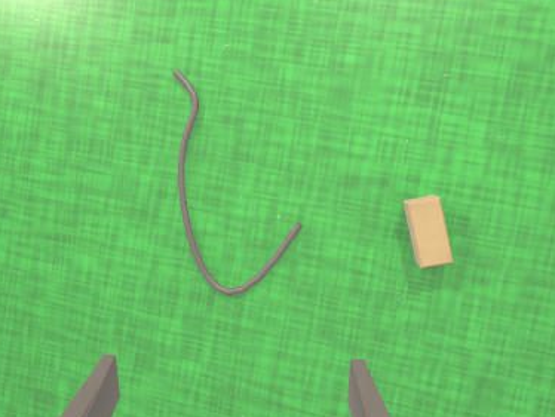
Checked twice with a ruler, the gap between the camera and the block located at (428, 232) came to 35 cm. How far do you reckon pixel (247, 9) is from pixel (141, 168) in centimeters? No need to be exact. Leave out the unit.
16
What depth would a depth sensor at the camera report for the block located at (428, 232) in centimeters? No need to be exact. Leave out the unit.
35
